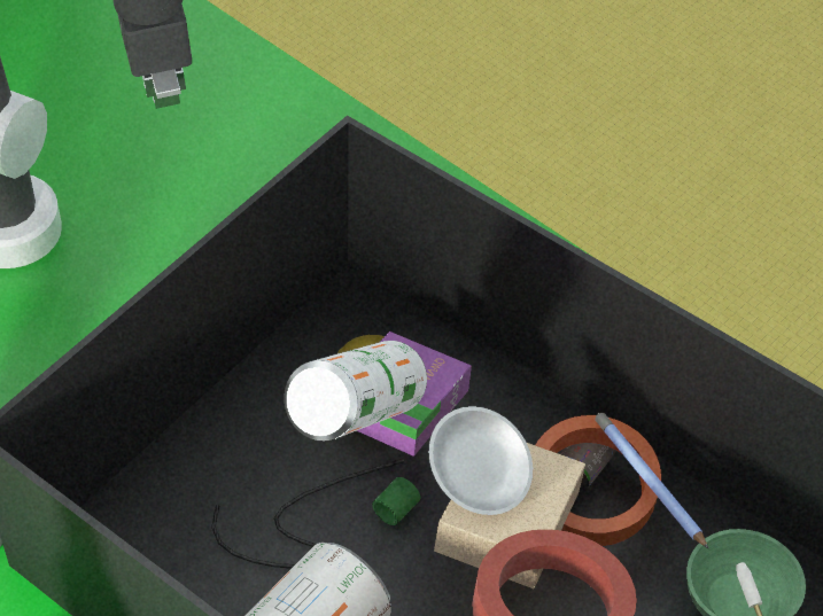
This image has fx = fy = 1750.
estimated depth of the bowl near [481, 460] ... 1.24 m
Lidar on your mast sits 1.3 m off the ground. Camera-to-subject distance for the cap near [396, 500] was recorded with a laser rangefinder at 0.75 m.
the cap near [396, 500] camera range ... 0.75 m
